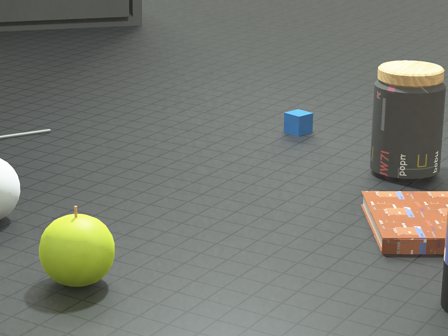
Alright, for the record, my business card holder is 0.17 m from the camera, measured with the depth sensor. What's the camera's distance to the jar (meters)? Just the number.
1.24
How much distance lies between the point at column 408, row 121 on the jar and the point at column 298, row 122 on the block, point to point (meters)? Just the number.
0.22
